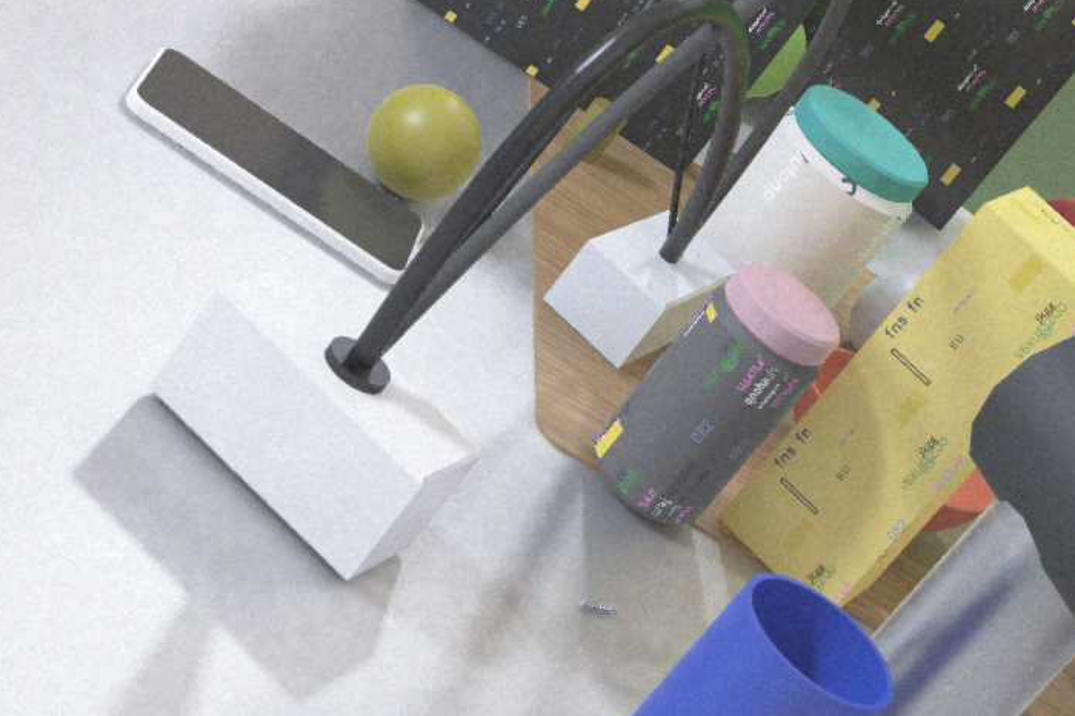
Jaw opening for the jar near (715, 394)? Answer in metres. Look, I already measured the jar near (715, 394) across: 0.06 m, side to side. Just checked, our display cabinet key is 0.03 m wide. 0.06 m
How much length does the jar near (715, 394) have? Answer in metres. Around 0.13 m
